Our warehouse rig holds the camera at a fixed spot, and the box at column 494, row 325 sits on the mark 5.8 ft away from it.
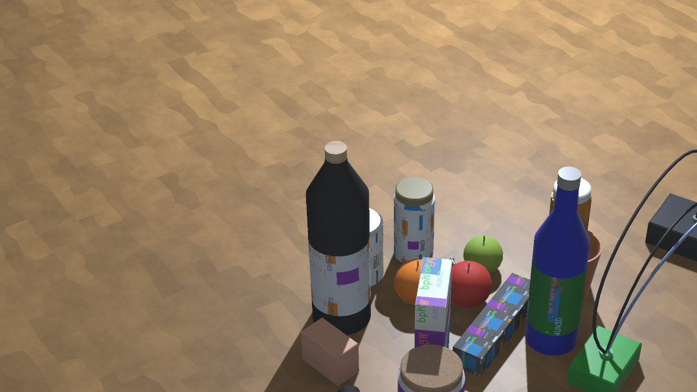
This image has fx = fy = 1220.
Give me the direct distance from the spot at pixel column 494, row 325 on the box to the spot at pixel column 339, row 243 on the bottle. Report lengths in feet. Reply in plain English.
It comes to 0.9 ft.
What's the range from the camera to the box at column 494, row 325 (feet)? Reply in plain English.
5.8 ft, going by the figure you gave.
